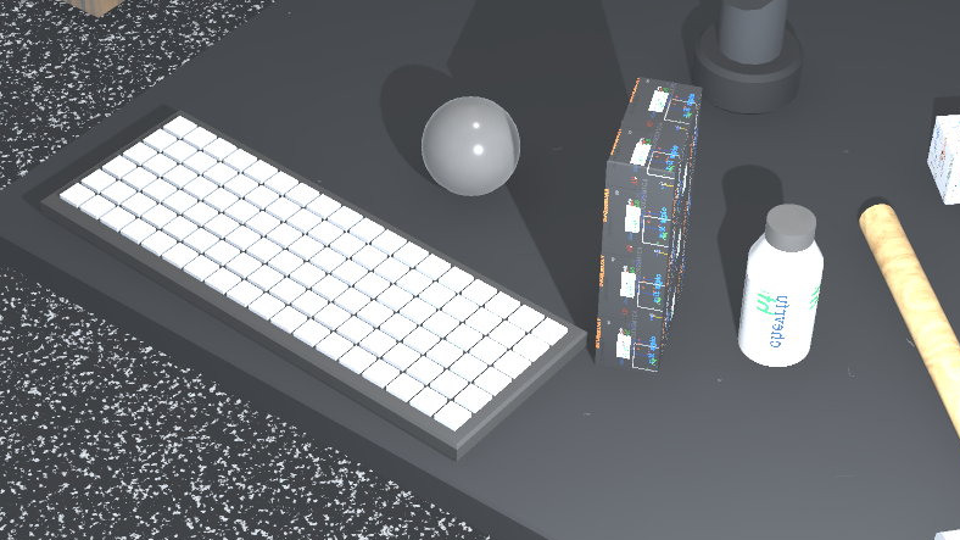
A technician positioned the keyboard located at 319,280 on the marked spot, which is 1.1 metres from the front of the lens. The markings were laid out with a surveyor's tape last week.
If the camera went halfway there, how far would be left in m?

0.55 m

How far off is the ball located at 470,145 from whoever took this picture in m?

1.13 m

